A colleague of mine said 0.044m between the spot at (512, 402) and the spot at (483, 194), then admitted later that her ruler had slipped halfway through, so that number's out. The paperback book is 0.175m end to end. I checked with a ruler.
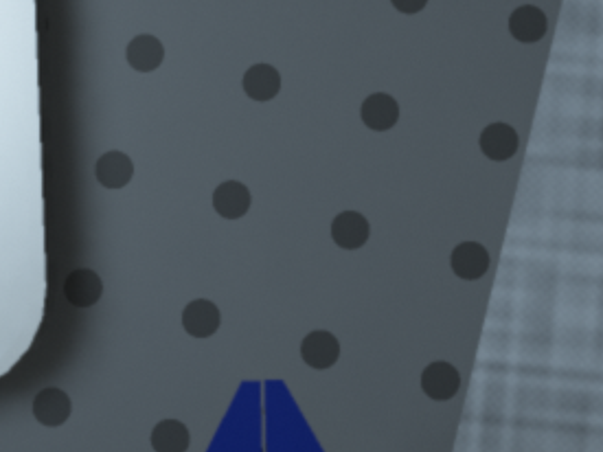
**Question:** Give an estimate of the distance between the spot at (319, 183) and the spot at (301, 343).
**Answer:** 0.045m.

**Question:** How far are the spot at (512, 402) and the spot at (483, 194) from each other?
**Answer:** 0.059m.

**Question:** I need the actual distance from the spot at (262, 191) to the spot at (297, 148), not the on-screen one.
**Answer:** 0.016m.

